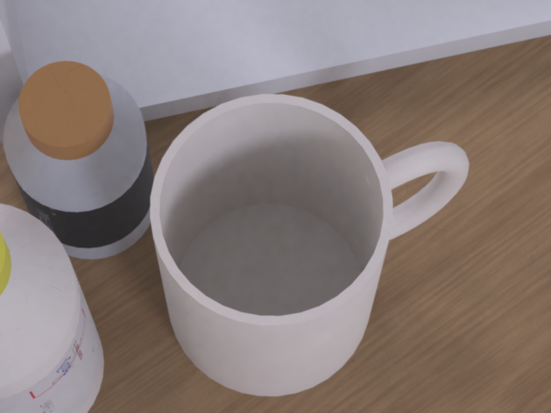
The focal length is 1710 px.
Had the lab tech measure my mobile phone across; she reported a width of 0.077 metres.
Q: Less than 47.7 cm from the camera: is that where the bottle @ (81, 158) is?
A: No
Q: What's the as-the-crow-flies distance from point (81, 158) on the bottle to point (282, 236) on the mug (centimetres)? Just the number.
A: 10.6
